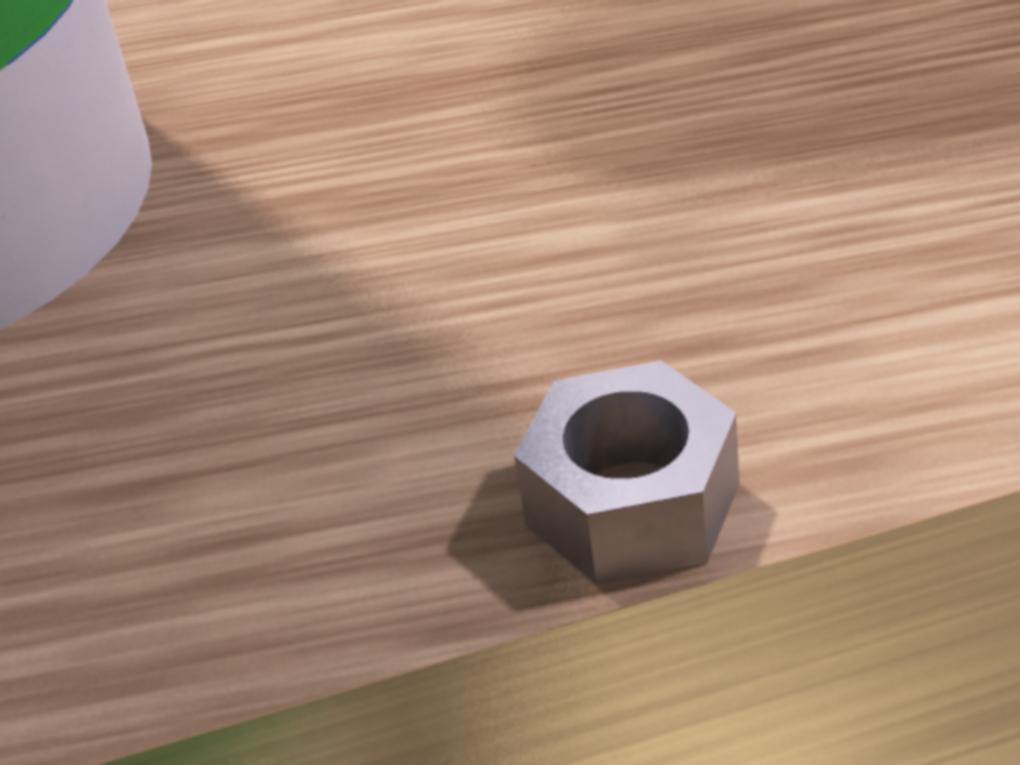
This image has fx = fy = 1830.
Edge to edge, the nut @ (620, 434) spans 2.9 cm.
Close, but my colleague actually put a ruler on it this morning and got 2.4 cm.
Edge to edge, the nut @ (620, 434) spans 2.4 cm.
